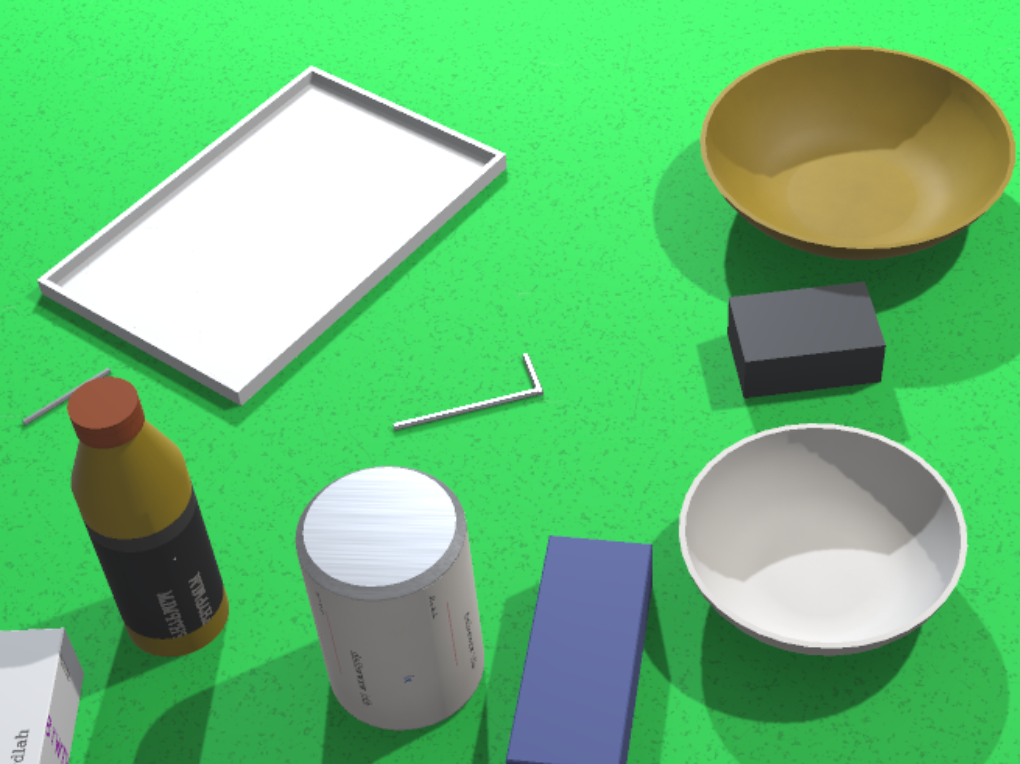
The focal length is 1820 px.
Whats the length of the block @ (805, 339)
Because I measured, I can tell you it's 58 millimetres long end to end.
58 millimetres
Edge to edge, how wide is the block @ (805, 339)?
About 40 millimetres
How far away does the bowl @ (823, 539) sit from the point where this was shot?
About 661 millimetres
